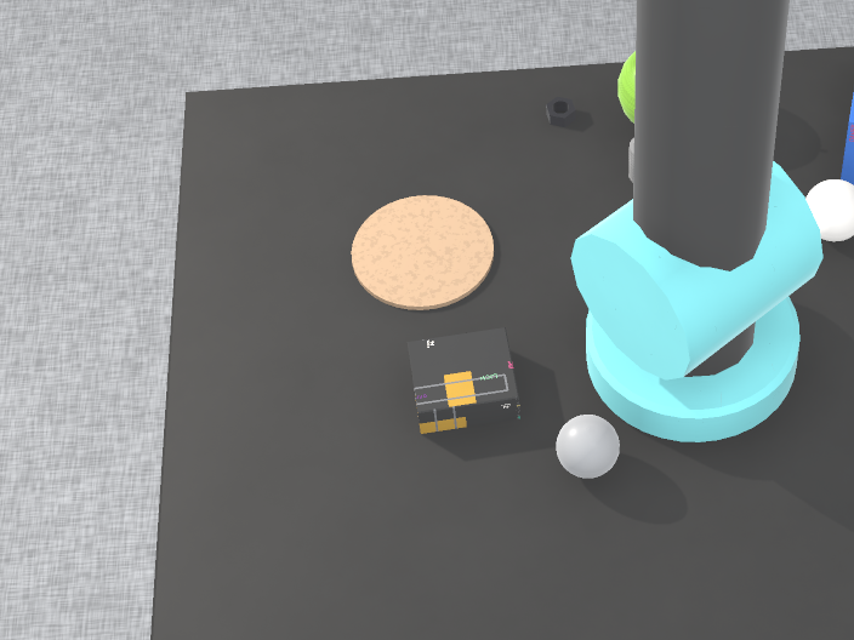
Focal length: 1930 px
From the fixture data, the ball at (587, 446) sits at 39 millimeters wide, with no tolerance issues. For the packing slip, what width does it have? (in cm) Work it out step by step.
True size ≈ 3.9 cm (given)
So the width is 3.9 cm.
